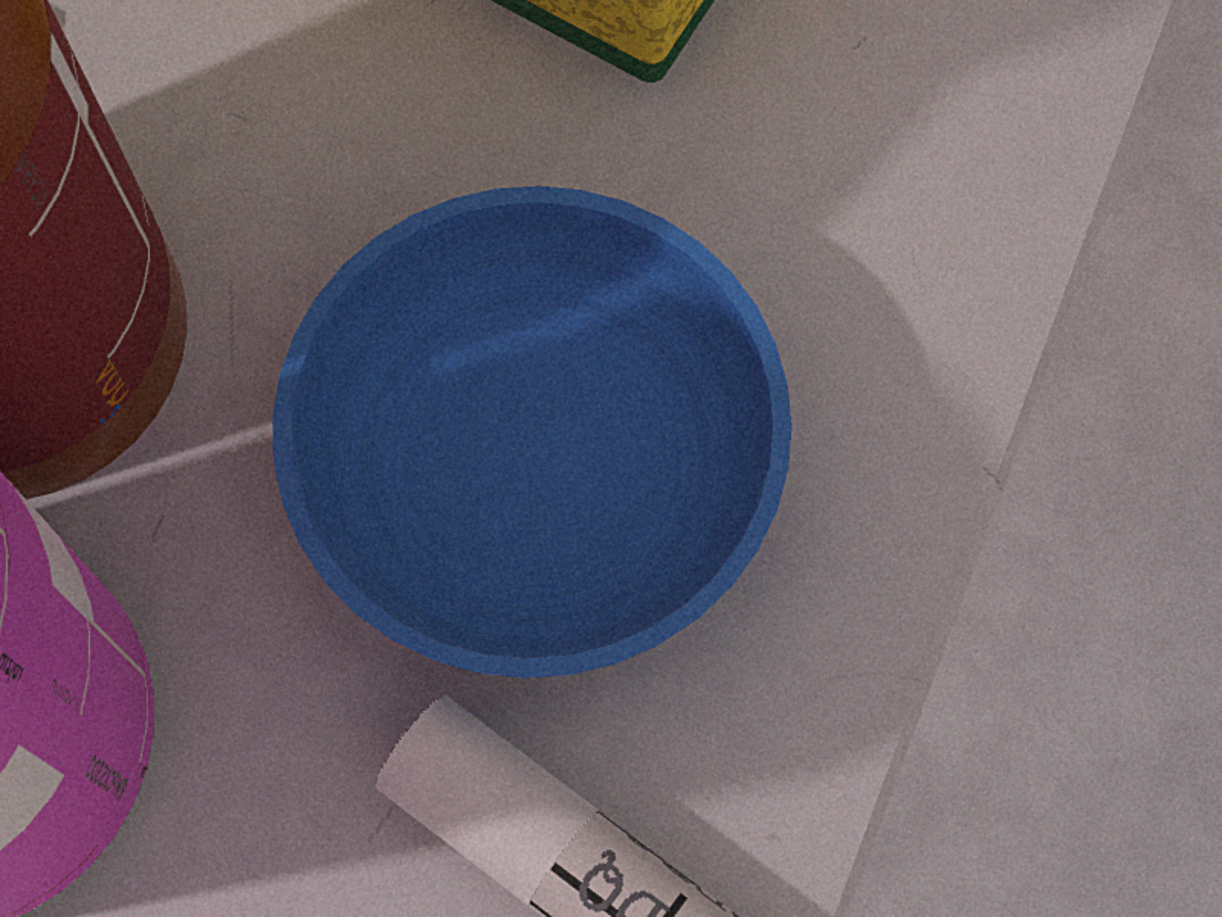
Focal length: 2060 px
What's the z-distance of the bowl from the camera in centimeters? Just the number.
34.9
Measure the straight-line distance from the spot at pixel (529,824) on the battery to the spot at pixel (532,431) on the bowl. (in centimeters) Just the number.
7
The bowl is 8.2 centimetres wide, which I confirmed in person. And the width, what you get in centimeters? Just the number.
8.2
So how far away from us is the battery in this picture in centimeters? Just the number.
31.3
